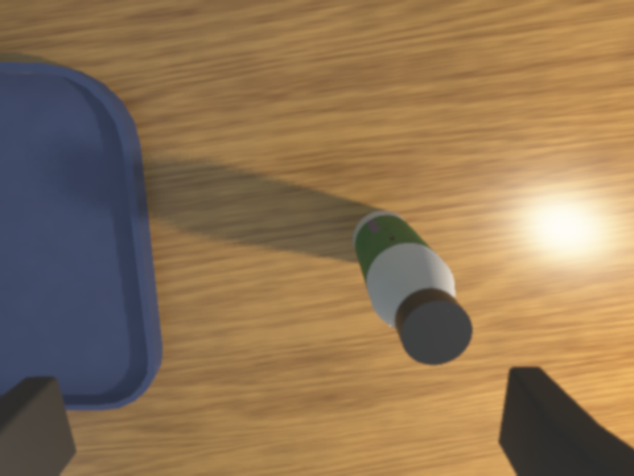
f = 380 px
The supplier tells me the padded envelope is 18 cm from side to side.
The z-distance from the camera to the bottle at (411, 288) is 17.1 cm.
